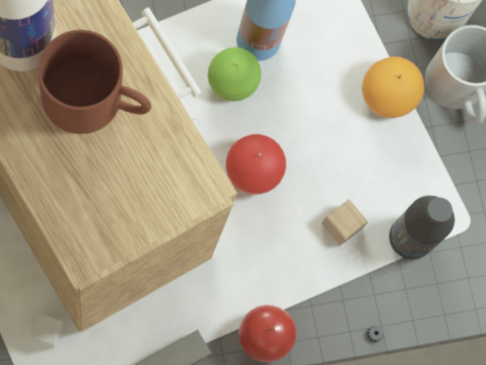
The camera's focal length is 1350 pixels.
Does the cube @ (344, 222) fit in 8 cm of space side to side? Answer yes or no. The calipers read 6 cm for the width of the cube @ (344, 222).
Yes

